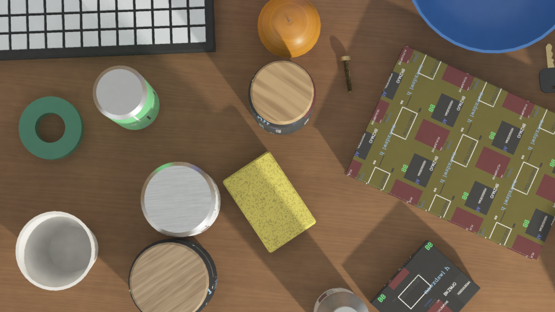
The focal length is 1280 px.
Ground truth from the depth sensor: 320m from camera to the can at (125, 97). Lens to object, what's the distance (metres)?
320m can't be right. It looks like about 1.23m.
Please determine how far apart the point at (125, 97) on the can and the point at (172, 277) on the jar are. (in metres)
roughly 0.18m
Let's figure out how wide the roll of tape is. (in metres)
Close to 0.07m.
